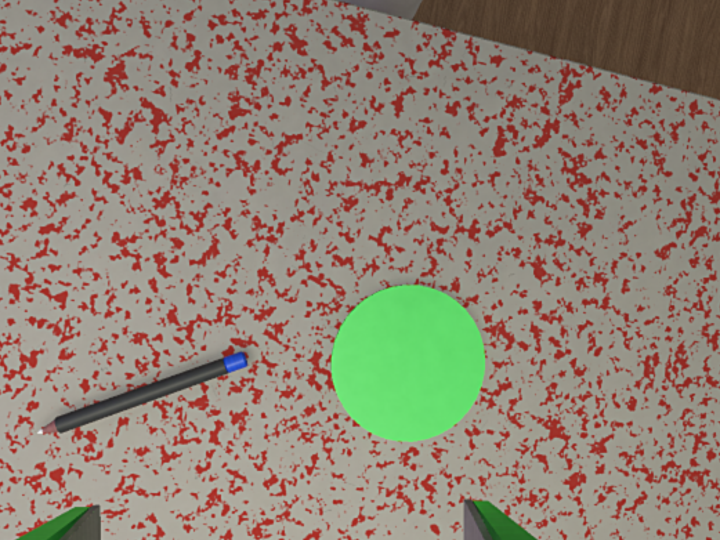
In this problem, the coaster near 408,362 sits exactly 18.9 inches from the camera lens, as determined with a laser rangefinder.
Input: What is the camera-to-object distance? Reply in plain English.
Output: The depth is 18.9 inches.
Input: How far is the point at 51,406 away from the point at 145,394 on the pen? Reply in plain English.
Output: I get 3 inches.
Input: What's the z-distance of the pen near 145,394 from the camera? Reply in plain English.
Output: The camera is 17.4 inches from the pen near 145,394.
